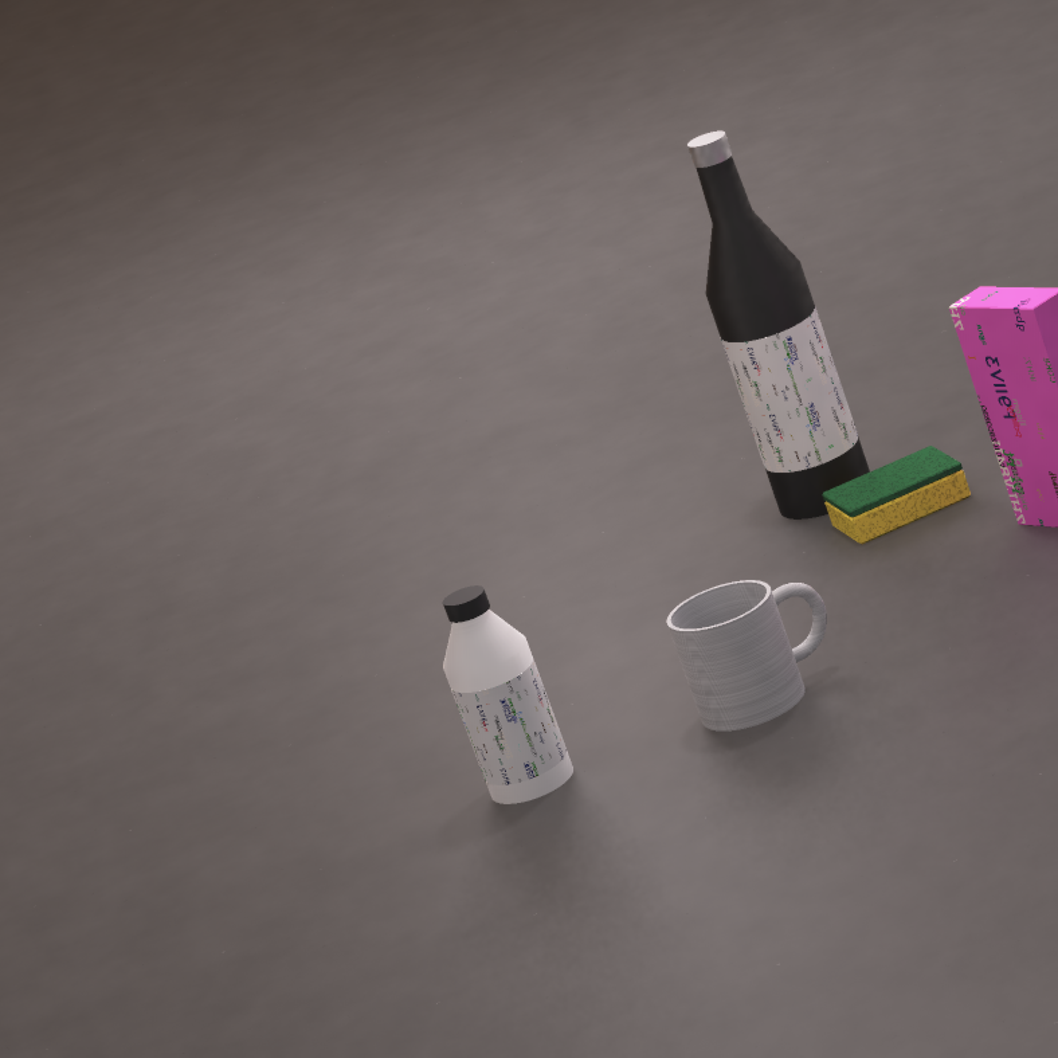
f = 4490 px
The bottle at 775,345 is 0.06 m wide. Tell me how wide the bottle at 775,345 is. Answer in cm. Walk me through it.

Real span = 6.0 cm, as given
Answer: 6.0 cm
